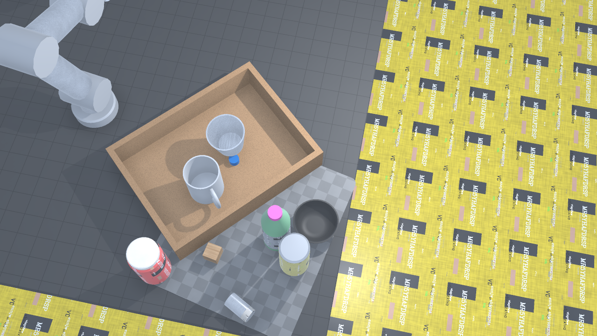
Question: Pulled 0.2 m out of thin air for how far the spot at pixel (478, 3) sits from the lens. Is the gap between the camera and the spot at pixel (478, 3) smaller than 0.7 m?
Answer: No.

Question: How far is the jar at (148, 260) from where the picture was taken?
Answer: I'd say 1.3 m.

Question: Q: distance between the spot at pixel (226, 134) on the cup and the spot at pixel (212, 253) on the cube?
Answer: Just about 0.3 m.

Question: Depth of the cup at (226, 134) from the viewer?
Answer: About 1.5 m from the camera.

